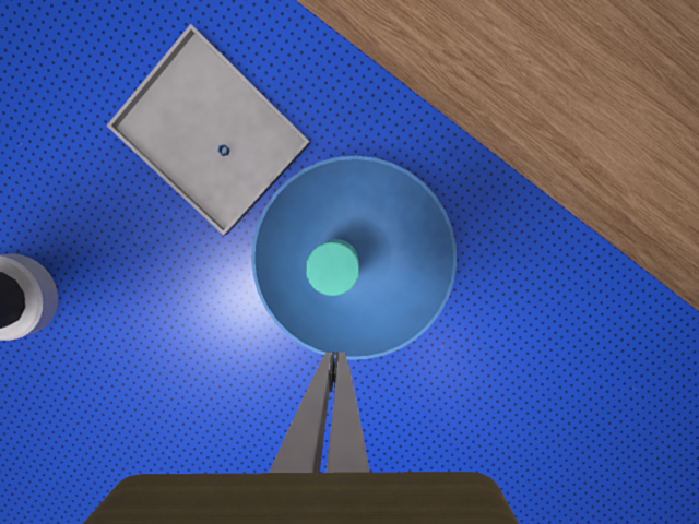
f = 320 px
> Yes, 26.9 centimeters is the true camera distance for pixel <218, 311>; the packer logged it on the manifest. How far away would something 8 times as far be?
215.2 centimeters
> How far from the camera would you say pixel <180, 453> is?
approximately 28.5 centimeters
